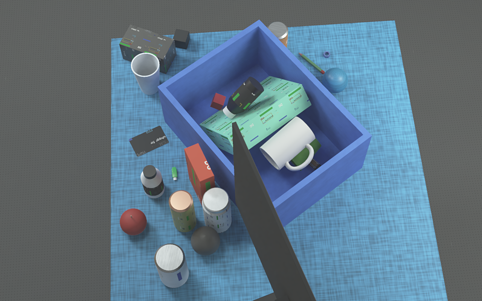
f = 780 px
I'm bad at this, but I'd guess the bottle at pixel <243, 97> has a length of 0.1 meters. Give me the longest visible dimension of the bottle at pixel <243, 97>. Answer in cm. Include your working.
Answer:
Distance ≈ 181.1 cm
Edges: (226, 115), (258, 81)
Span in pixels = √((258 − 226)² + (115 − 81)²) = 47 px
Real span = distance × span in pixels / focal length = 181.1 × 47 / 780 = 10.9 cm
